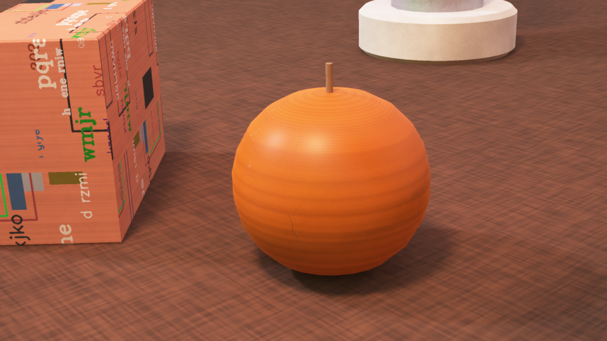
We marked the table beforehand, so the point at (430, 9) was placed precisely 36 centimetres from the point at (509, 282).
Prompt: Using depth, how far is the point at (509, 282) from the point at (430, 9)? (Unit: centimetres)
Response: No need to estimate: it's 36 centimetres.

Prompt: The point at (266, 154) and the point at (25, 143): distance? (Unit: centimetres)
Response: Straight line: 10.2 centimetres.

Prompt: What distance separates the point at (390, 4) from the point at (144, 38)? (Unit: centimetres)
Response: 30.5 centimetres

